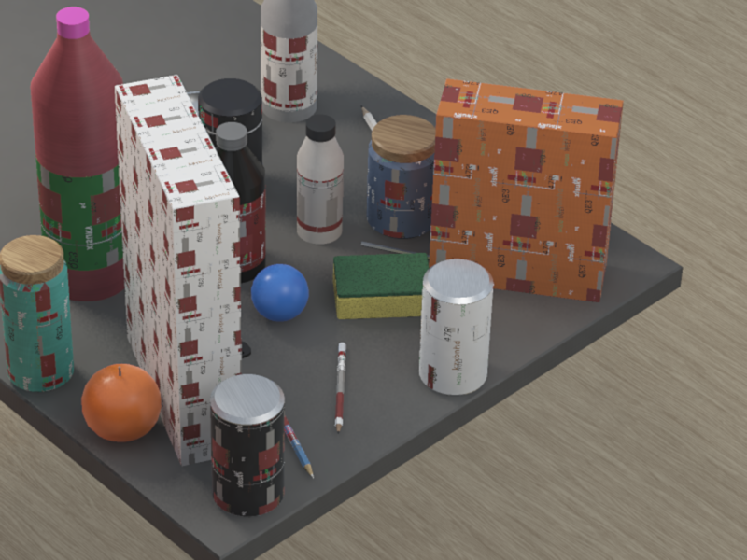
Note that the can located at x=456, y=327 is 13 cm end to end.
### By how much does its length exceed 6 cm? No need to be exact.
7 cm.

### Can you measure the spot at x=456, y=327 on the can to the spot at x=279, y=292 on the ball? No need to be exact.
20 cm.

